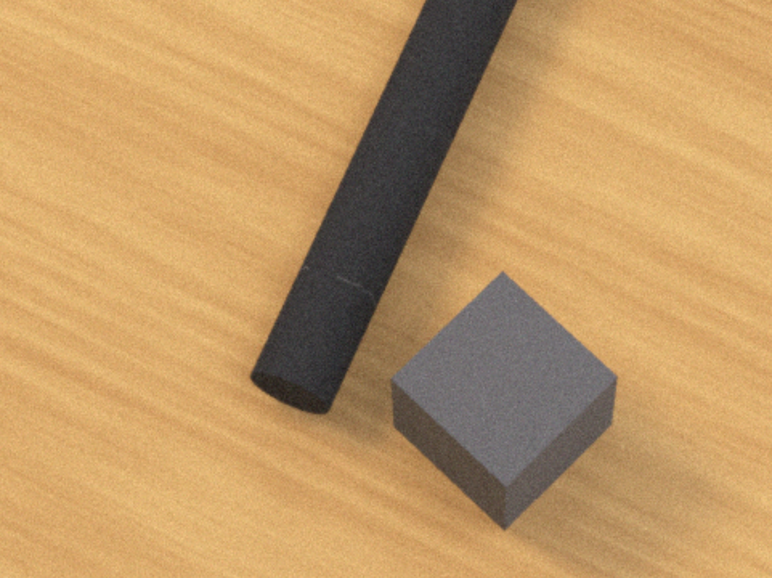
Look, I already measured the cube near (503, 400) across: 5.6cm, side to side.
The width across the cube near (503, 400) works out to 5.6cm.
